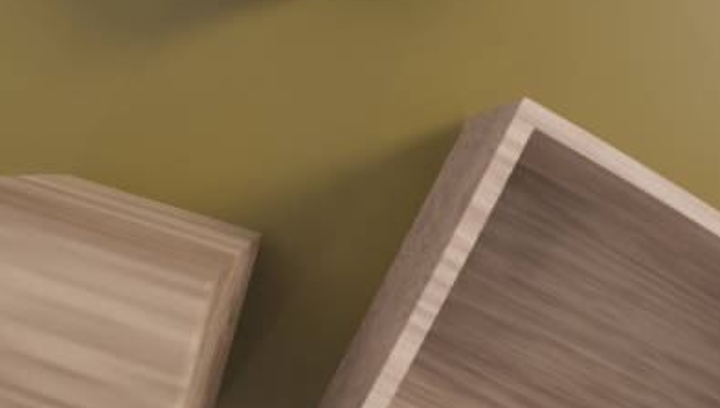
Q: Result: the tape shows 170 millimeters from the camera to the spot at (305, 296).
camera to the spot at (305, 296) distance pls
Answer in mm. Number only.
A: 170
